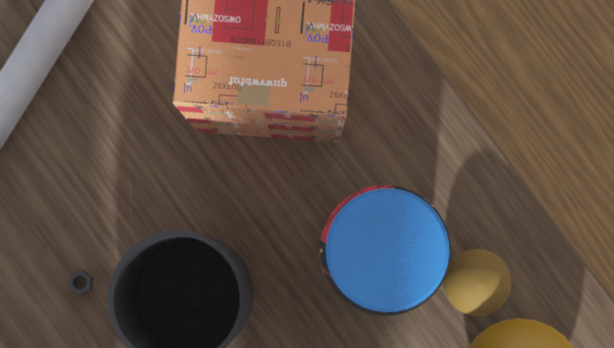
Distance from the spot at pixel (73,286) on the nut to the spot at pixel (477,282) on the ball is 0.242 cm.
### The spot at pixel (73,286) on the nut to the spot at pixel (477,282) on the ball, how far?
I think there's been a mix-up: it looks like 0.242 metres, not 0.242 cm.

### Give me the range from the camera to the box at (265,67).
approximately 0.692 metres

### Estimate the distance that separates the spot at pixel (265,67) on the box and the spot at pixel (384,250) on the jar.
approximately 0.11 metres

